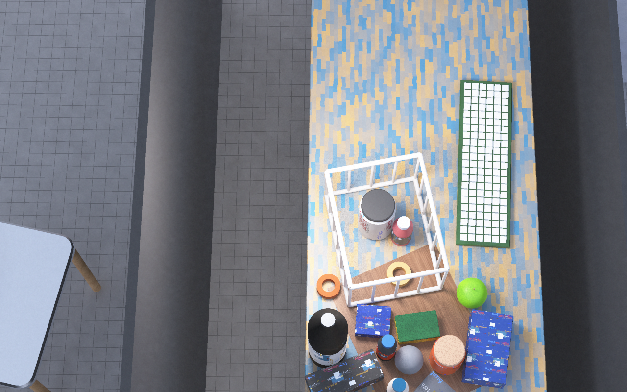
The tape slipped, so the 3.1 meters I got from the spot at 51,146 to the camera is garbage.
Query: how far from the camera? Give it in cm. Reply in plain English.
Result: I'd estimate 391cm.
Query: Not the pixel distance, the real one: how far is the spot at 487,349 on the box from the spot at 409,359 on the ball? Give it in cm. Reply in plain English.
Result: About 18cm apart.
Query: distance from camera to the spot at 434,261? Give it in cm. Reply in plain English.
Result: The depth is 286cm.
